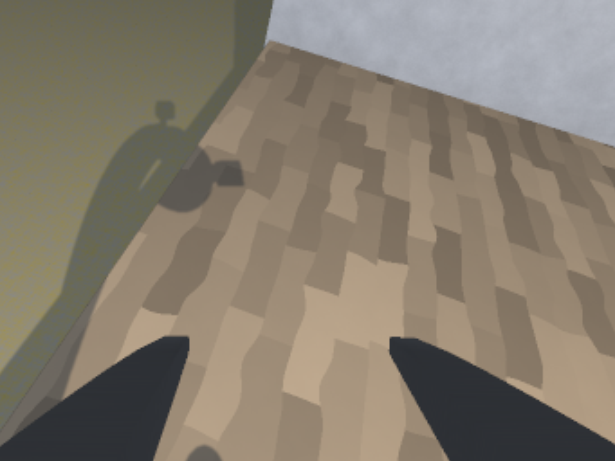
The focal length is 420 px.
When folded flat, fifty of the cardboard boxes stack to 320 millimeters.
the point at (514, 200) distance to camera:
830 millimeters
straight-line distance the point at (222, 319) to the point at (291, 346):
85 millimeters
